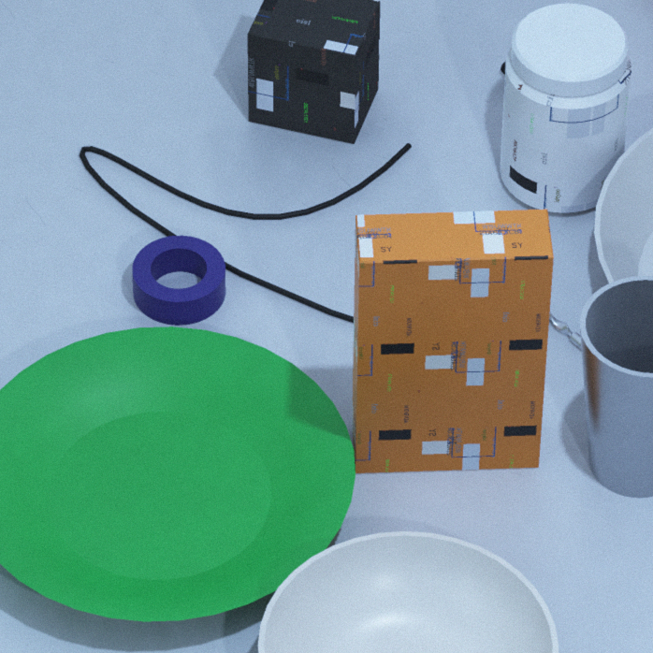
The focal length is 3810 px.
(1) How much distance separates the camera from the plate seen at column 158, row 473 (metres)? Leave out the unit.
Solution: 2.07
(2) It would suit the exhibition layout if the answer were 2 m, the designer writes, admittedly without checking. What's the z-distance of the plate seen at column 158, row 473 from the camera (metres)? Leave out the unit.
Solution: 2.07
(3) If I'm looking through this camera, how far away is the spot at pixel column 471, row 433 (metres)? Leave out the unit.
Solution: 2.05
